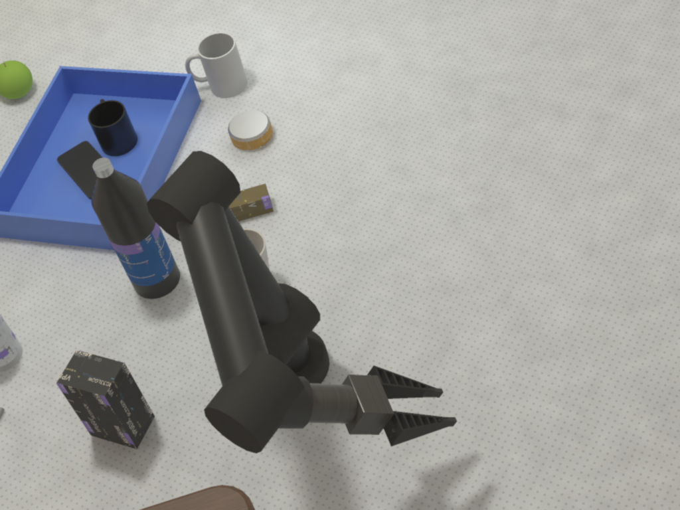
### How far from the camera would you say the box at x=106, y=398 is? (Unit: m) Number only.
1.8

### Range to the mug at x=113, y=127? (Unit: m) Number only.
2.3

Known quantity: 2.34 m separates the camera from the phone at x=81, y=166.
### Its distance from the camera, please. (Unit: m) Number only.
2.34

